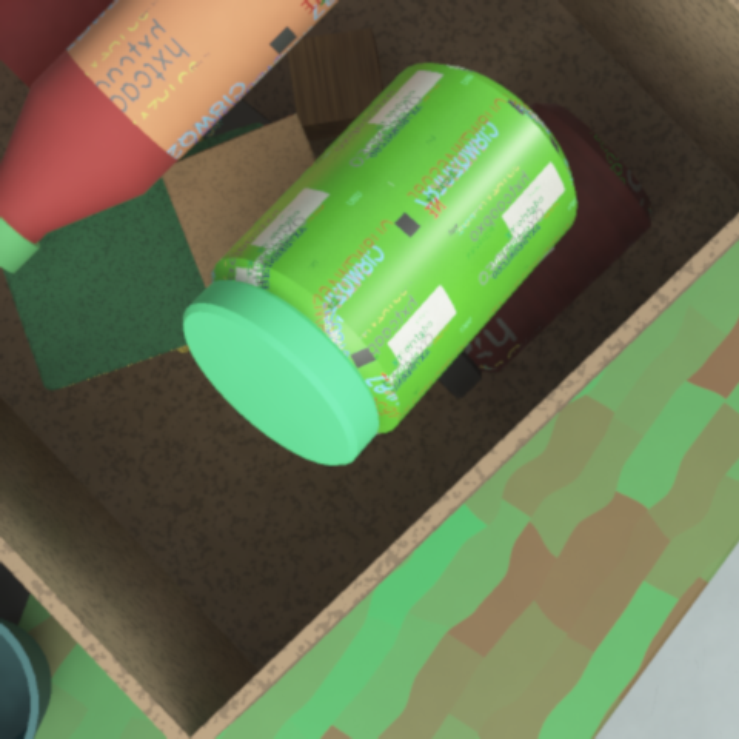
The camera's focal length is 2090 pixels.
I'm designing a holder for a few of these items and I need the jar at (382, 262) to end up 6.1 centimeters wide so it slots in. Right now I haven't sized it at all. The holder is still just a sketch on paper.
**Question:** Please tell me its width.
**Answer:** 7.7 centimeters

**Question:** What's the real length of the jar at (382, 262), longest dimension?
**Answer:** 14.1 centimeters

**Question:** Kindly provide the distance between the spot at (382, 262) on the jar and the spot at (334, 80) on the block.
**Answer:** 21.9 centimeters

